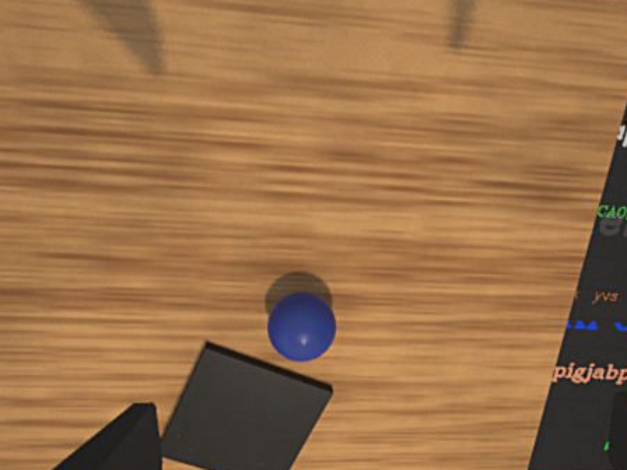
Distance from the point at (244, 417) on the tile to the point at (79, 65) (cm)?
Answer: Straight line: 21.3 cm.
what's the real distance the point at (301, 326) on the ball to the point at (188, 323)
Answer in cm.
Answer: My estimate is 7.4 cm.
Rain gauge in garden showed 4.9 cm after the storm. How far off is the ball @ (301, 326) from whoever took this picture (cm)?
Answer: The ball @ (301, 326) sits about 27.6 cm away.
